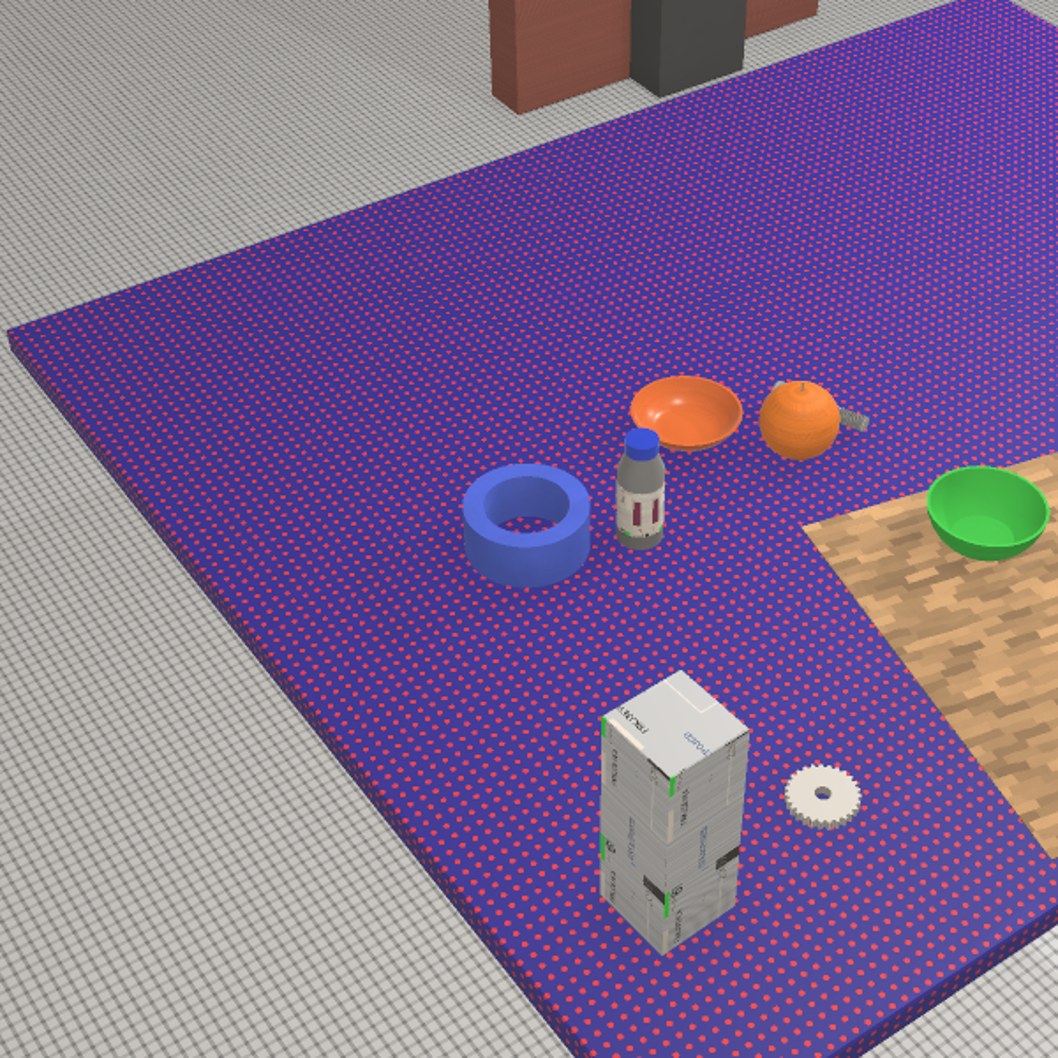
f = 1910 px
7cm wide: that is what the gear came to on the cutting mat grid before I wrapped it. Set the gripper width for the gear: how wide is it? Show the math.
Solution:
Physical size ~ 7.0 cm (given)
There's nothing to calculate: the width is 7.0 cm.
